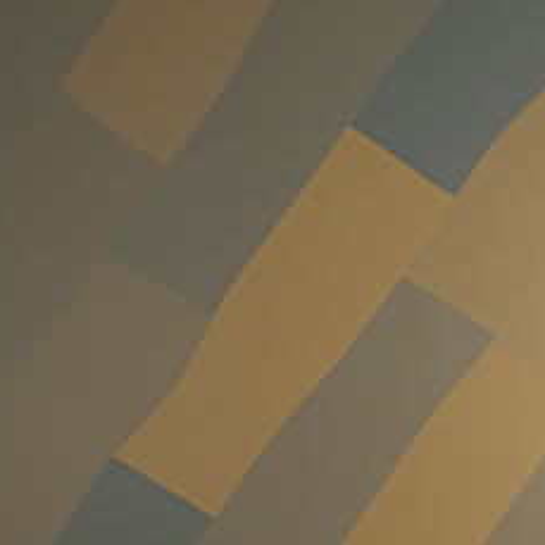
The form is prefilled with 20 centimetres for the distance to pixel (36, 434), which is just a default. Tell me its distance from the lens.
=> 42.4 centimetres
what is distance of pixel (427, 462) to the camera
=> 42 centimetres
